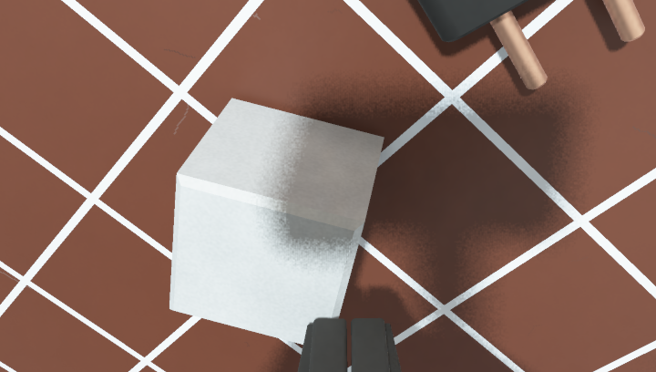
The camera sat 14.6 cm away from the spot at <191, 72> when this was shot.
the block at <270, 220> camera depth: 11.9 cm
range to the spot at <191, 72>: 14.6 cm
